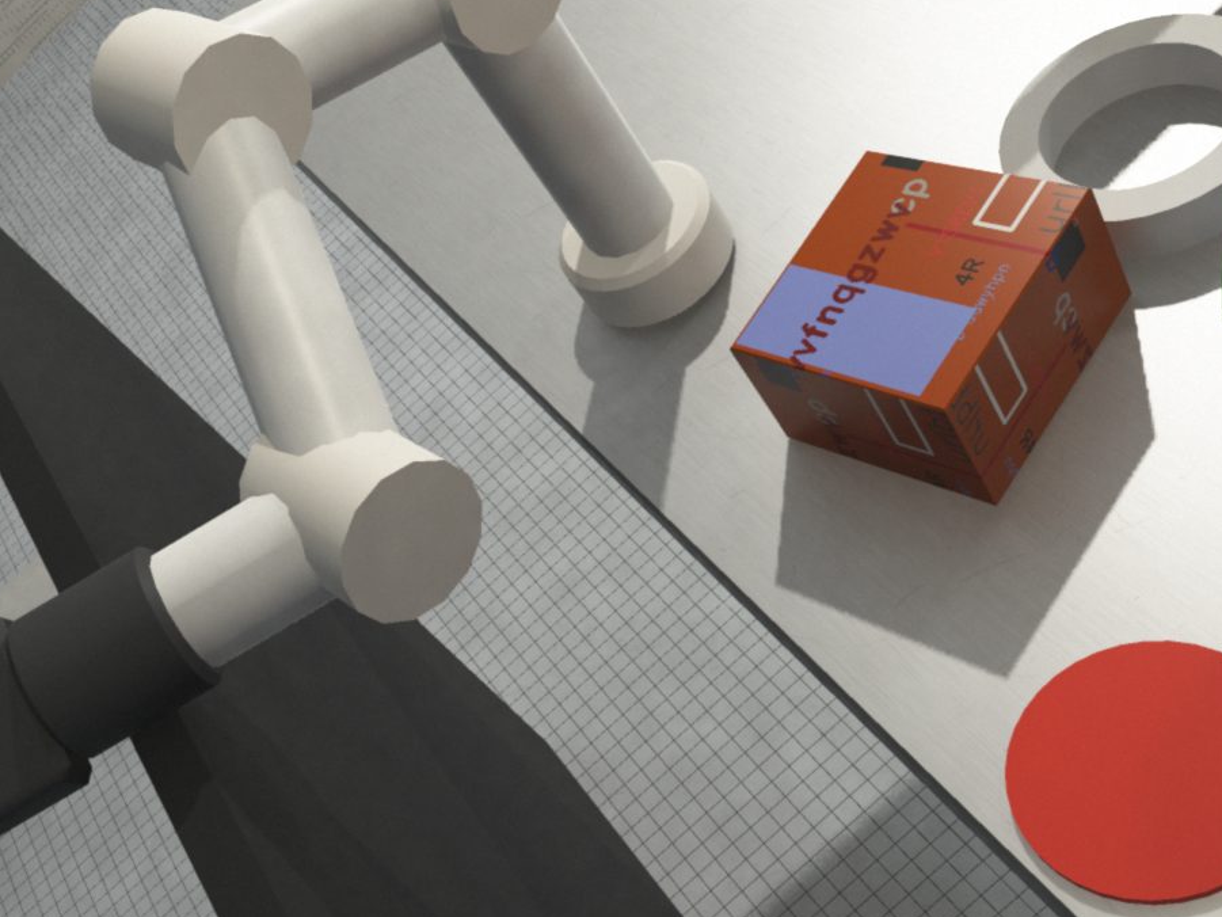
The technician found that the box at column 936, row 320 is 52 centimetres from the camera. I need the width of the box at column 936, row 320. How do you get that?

Distance = 52.0 cm (given)
Edges: (812, 232), (1067, 394)
Apparent size = √((1067 - 812)² + (394 - 232)²) = 302 px
Focal length ≈ 1700 px
Physical size = distance × apparent size / focal length = 52.0 × 302 / 1700 = 9.2 cm
